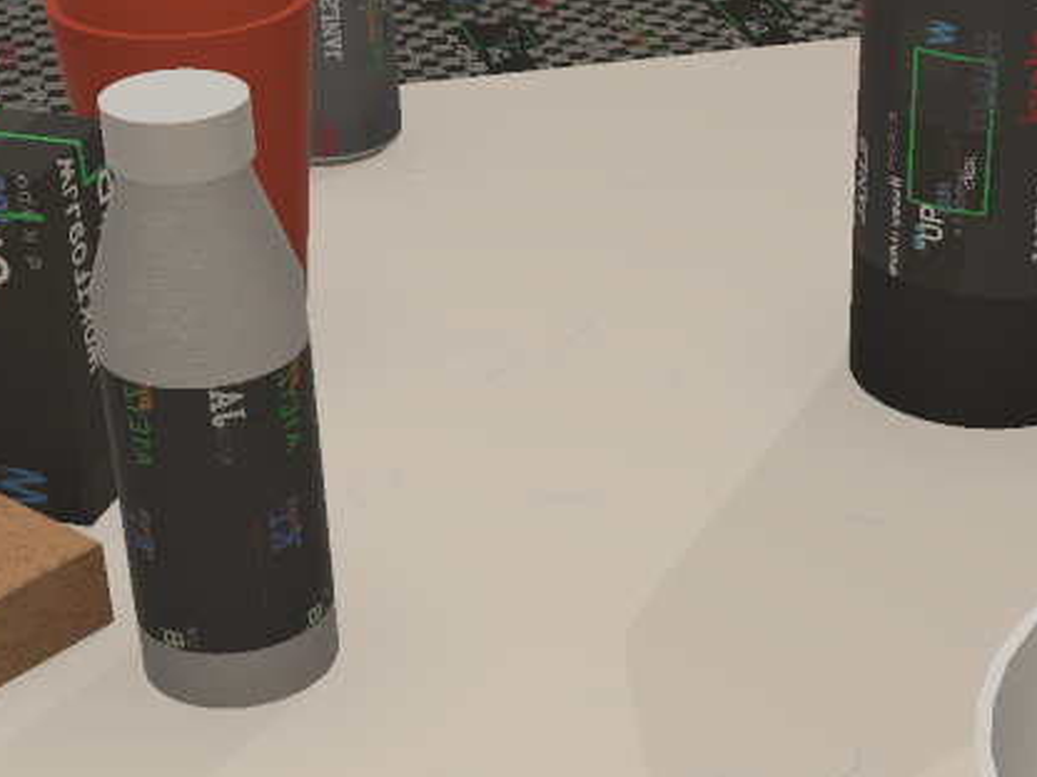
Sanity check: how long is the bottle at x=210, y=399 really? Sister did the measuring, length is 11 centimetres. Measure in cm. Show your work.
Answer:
True size ~ 11.0 cm (as stated)
No estimate is needed, so the answer is 11.0 cm.
